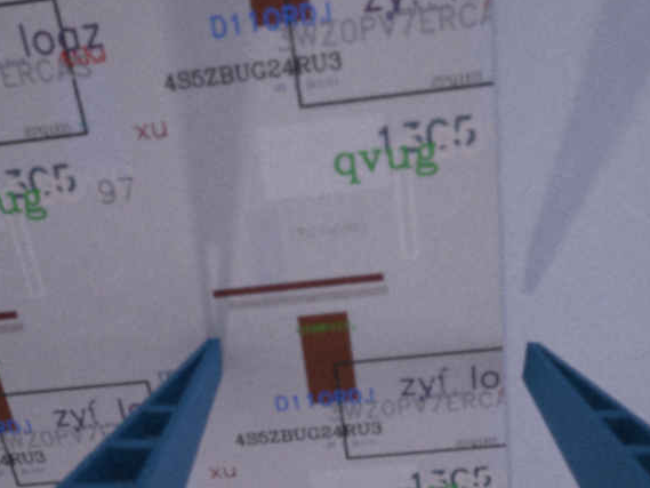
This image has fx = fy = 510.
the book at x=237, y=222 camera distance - 11.4 cm.
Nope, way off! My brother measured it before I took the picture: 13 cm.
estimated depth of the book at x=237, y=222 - 13 cm.
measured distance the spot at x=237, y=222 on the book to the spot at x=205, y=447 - 6.9 cm.
